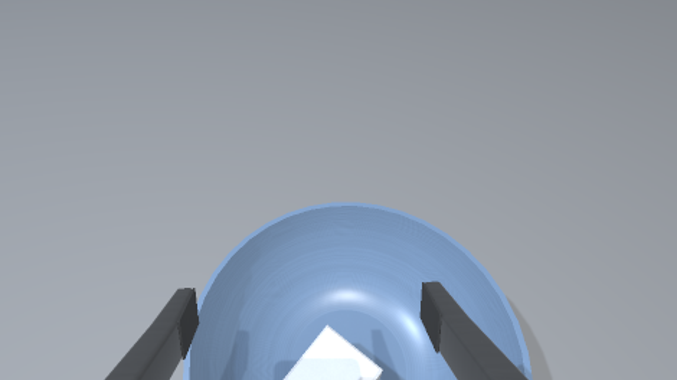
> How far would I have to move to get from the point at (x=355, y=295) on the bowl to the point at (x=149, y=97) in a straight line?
approx 11.7 in
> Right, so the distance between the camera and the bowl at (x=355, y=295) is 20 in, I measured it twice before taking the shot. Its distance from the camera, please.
20 in.
